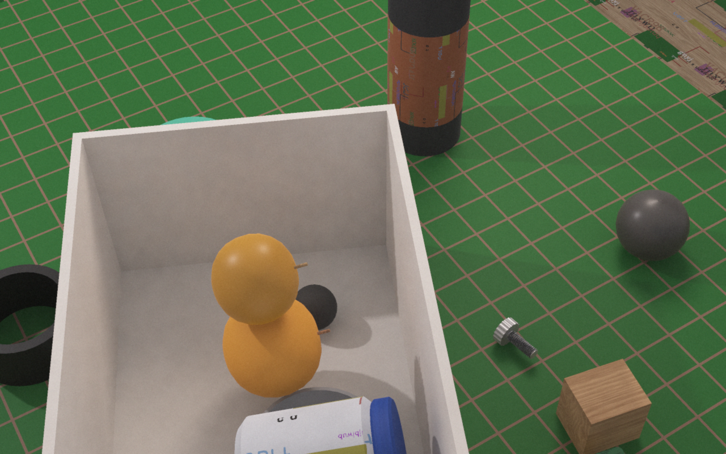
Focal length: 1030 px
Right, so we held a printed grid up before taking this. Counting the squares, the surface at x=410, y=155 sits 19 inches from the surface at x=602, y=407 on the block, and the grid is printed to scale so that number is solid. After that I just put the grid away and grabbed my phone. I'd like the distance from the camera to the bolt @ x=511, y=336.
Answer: 46.3 inches
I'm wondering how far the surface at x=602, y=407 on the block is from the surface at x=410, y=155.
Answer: 19 inches
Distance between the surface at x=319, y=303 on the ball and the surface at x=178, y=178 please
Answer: 8.4 inches
